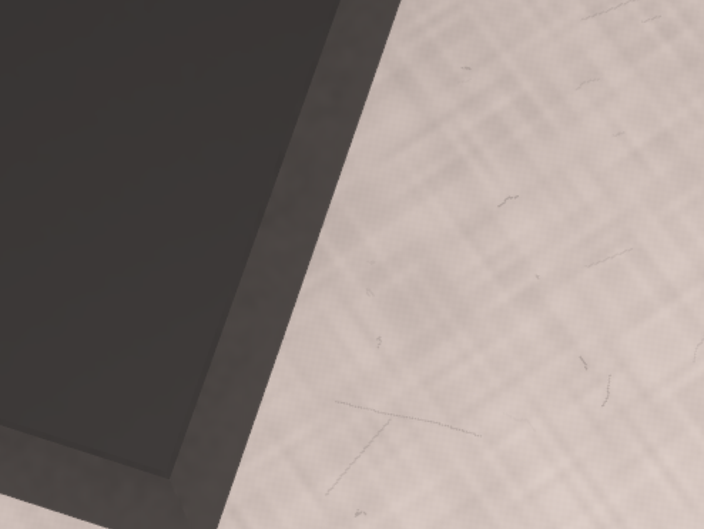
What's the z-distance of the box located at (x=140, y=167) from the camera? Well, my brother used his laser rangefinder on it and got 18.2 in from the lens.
18.2 in
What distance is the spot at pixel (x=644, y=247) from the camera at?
21.9 in
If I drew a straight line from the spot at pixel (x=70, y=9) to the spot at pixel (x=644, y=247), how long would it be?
6.4 in
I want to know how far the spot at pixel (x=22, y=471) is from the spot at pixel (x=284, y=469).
2.9 in
